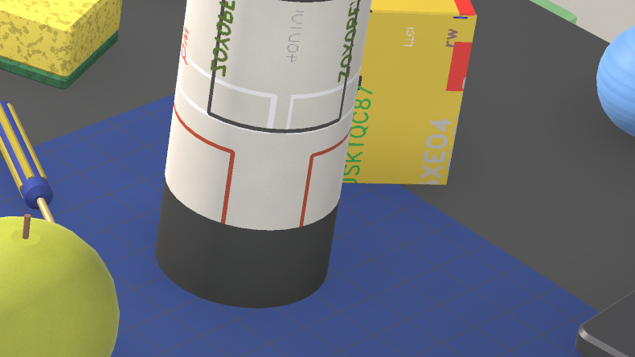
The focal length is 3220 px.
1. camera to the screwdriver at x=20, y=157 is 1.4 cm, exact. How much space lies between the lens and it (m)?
1.4 cm can't be right. It looks like about 1.43 m.
